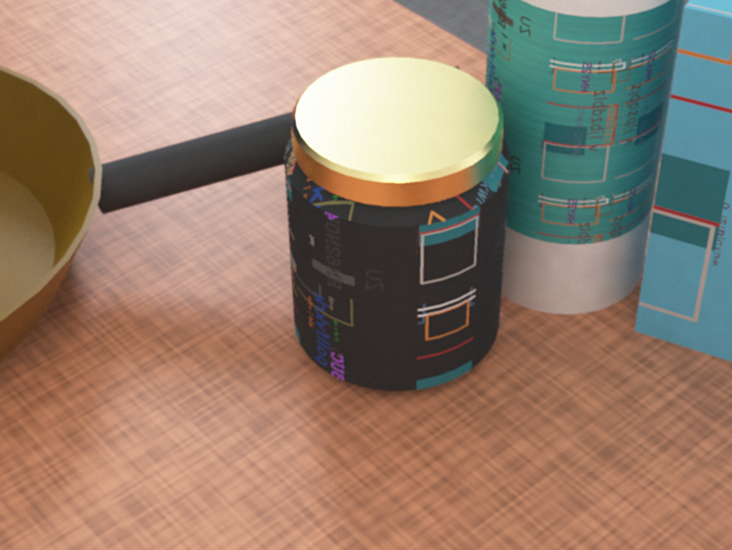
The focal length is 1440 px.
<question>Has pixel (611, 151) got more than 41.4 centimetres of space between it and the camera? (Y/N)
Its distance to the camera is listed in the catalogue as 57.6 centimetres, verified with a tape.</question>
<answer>Y</answer>
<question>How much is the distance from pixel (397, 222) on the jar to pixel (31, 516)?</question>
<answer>18 centimetres</answer>
